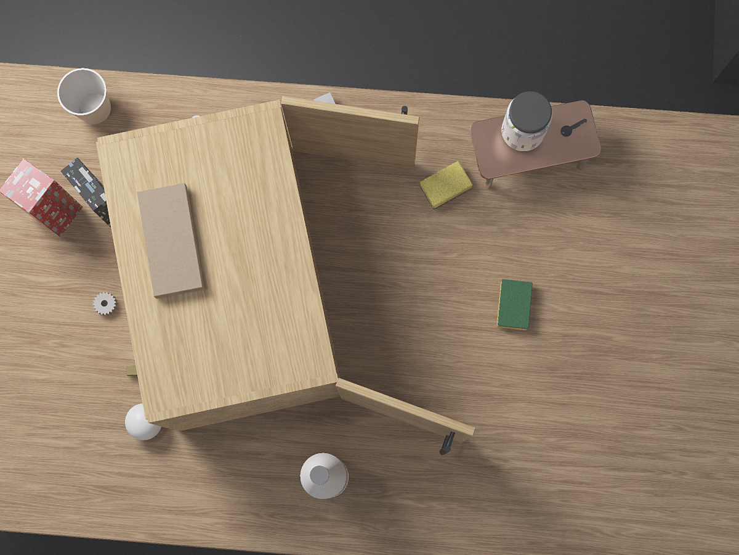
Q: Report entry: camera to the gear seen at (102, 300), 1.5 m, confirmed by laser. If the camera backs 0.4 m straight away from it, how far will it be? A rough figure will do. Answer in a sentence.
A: That comes to 1.9 m.
